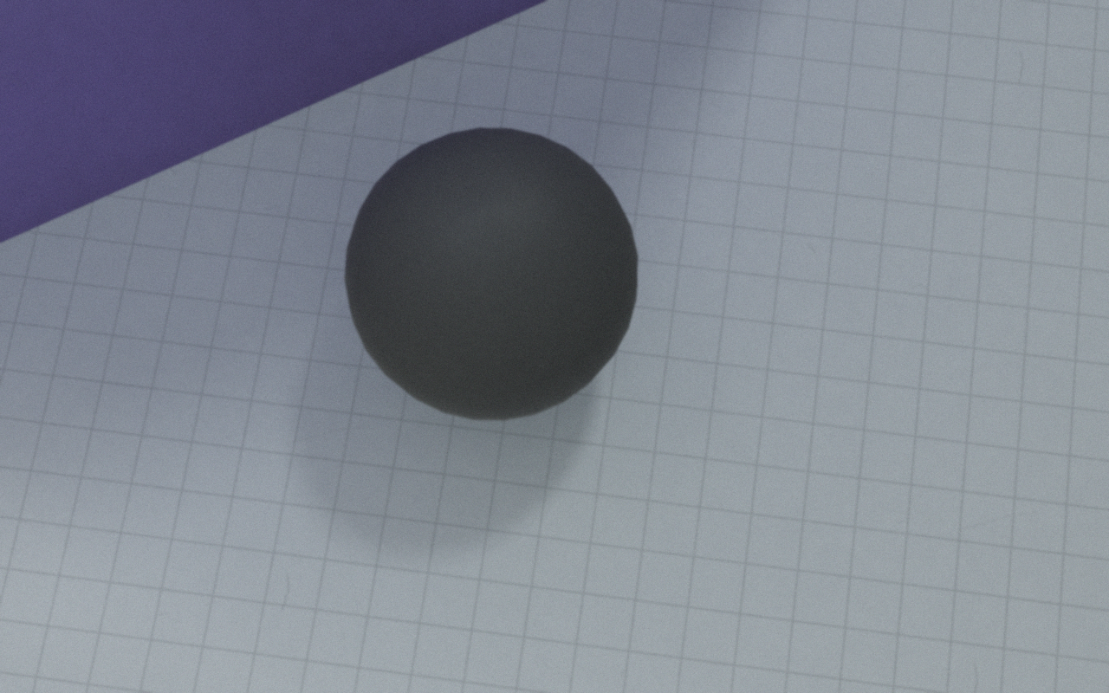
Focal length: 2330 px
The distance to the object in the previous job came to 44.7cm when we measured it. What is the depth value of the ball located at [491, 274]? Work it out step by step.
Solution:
True size ~ 6.5 cm
Edge pixels: (345, 274), (637, 274)
Size in the image = 637 - 345 = 292 px
Distance = focal length * true size / size in the image = 2330 * 6.5 / 292 = 51.9 cm
